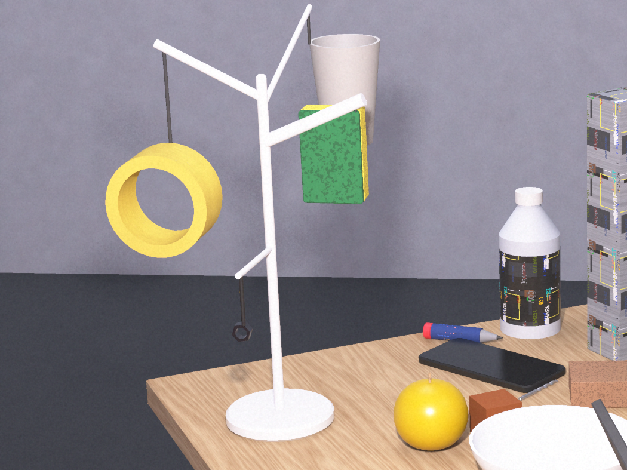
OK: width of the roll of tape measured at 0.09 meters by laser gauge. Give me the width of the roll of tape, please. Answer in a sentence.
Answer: The width of the roll of tape is 0.09 meters.
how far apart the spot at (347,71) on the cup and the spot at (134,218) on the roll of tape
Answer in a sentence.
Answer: The segment joining the spot at (347,71) on the cup and the spot at (134,218) on the roll of tape has a length of 0.22 meters.
